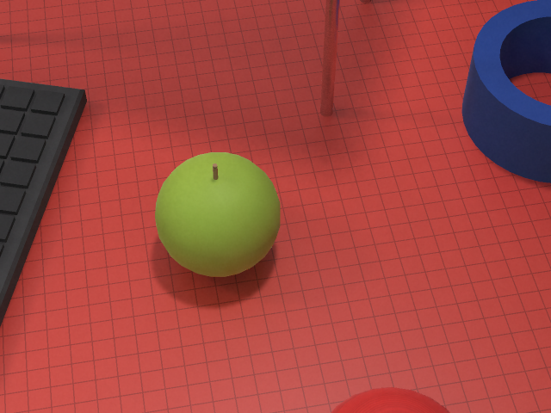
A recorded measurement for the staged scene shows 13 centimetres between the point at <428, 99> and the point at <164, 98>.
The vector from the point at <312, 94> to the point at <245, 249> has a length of 12.3 centimetres.
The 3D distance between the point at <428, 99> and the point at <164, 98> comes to 13 centimetres.
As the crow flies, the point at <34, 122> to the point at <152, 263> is 9.3 centimetres.
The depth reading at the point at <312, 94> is 52.9 centimetres.
